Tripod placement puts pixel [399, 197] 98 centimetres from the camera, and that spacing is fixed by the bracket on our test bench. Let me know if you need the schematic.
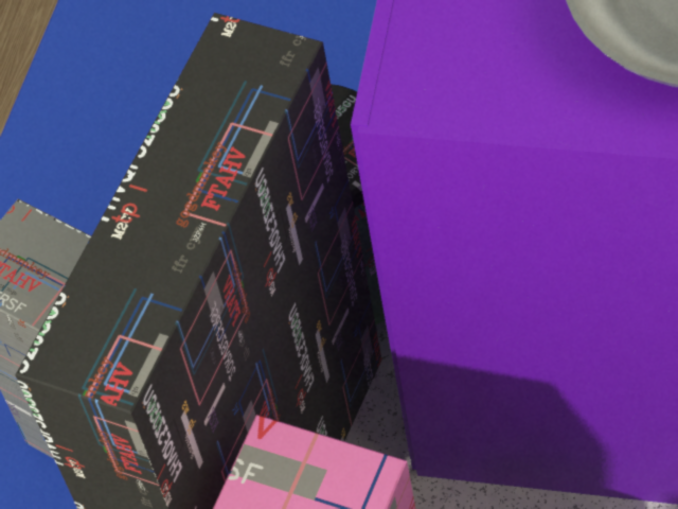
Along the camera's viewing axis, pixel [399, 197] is 98 centimetres out.
